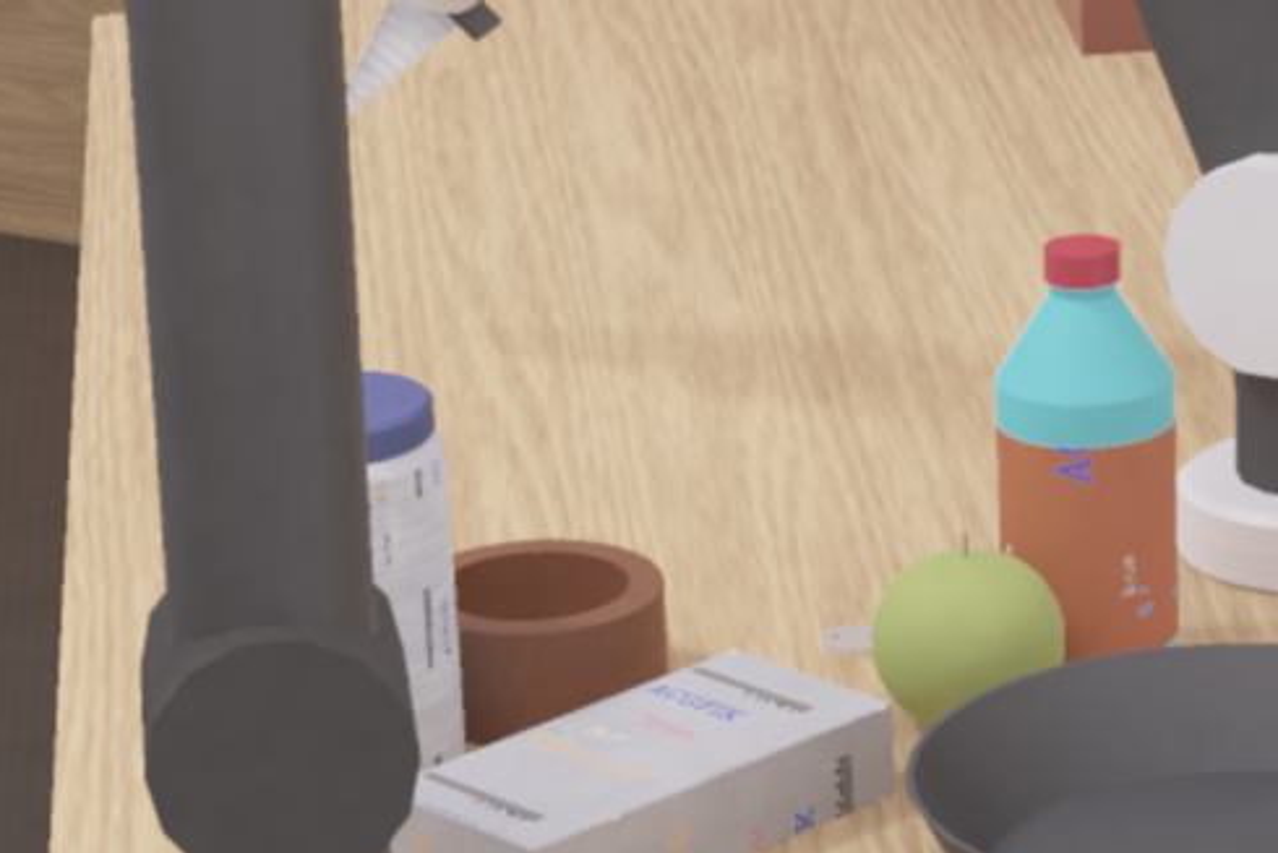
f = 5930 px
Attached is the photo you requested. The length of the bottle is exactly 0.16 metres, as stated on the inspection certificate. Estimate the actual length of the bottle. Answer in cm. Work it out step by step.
True size = 16.0 cm, as given
Answer: 16.0 cm
